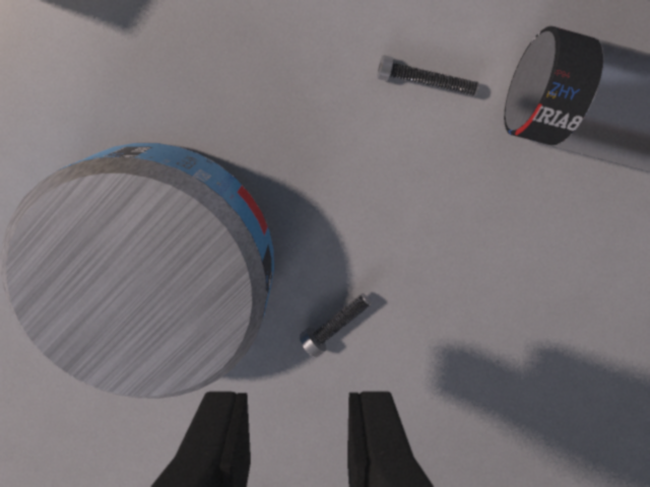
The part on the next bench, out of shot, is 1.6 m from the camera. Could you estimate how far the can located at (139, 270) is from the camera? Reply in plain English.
0.164 m from the camera.
